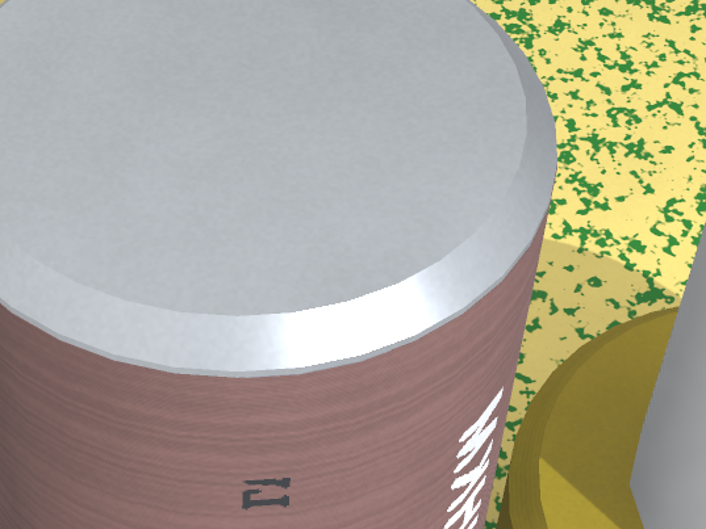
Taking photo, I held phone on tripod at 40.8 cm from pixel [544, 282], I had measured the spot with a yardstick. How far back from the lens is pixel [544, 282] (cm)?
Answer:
40.8
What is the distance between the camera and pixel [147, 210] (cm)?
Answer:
22.4
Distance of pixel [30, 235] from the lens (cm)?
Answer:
22
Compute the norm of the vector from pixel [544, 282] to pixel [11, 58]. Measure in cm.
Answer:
19.5
